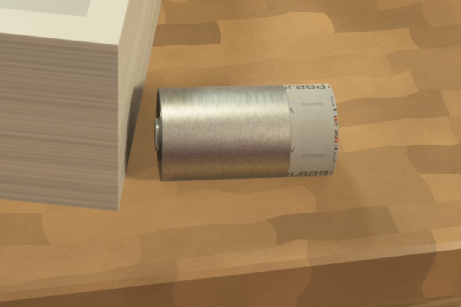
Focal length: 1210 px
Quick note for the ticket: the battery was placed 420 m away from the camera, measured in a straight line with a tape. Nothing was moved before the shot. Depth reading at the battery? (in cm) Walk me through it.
420 m can't be right, so I'll go by the picture.
Real size ≈ 3.2 cm
Edge pixels: (245, 85), (247, 178)
Size in pixels = √((247 - 245)² + (178 - 85)²) = 93 px
Distance = focal length · real size / size in pixels = 1210 · 3.2 / 93 = 41.6 cm
